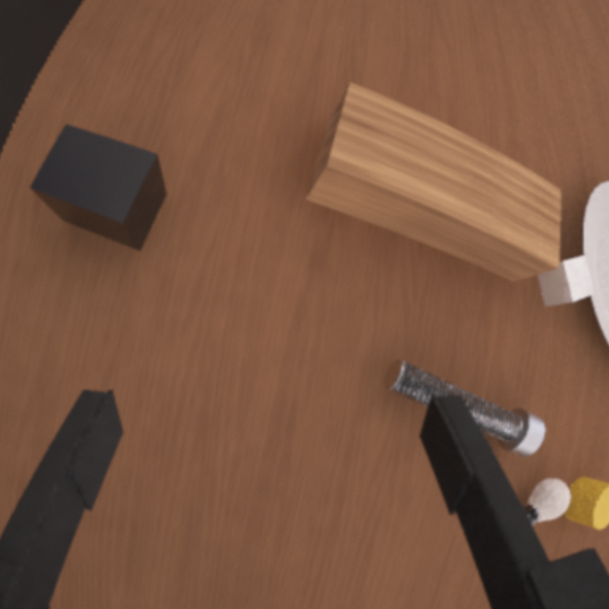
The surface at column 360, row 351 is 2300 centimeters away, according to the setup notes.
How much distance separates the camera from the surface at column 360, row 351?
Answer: I think there's been a mix-up: it looks like 19.8 centimeters, not 2300 centimeters.
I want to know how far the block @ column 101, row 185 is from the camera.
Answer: 13.8 centimeters.
